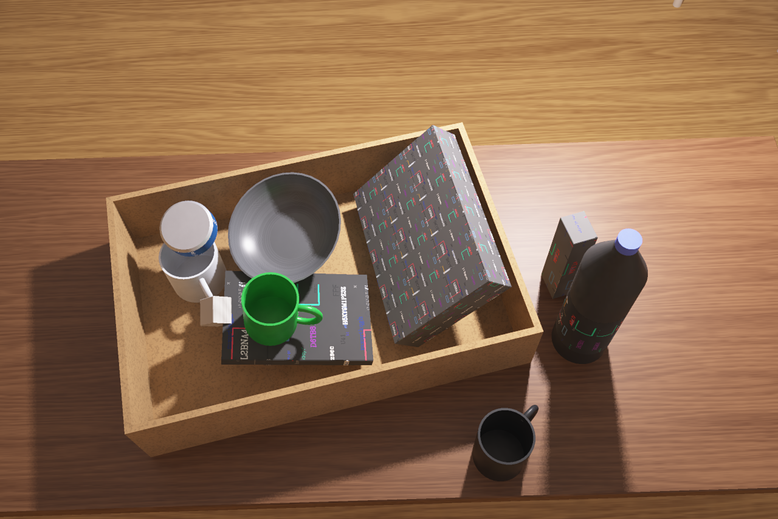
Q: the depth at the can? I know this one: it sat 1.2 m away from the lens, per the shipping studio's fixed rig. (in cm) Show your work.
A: Distance ≈ 120.0 cm (given)
So the depth is 120.0 cm.
